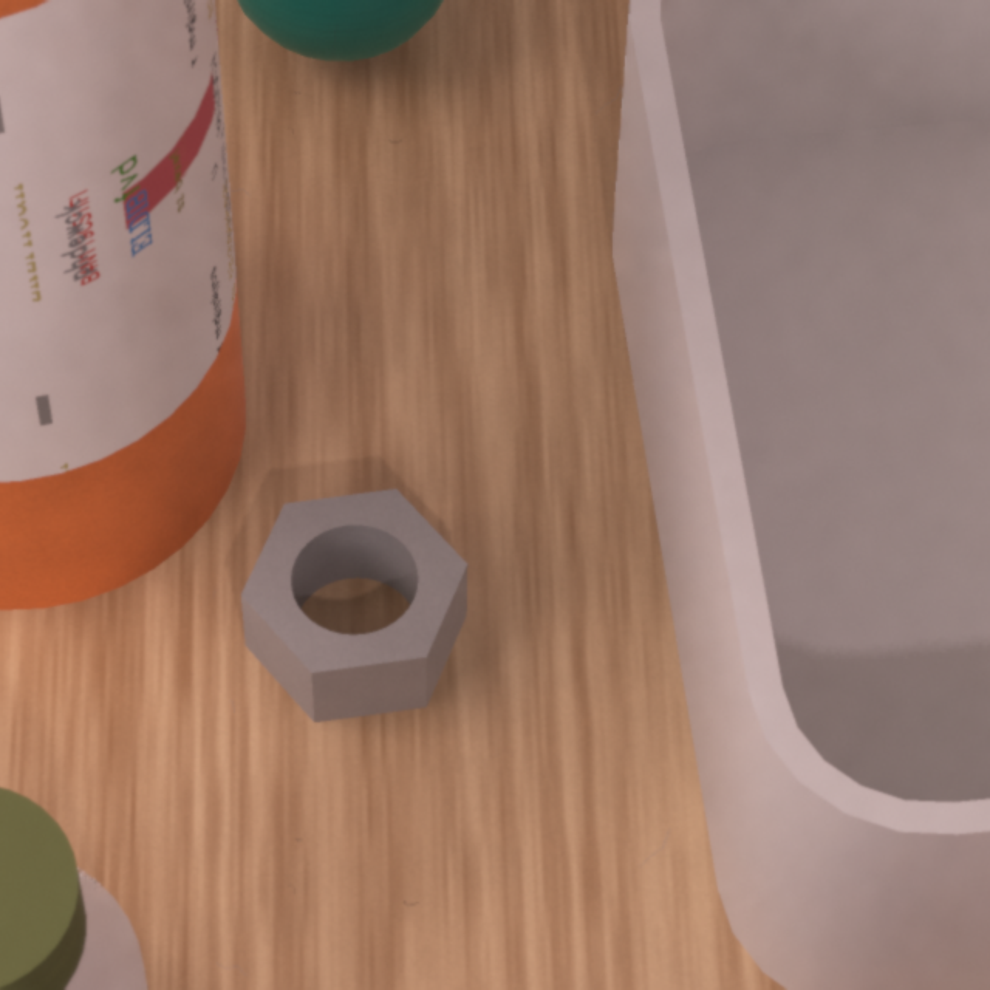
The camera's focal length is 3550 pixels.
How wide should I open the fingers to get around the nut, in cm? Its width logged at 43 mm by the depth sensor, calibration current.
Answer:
4.3 cm wide.
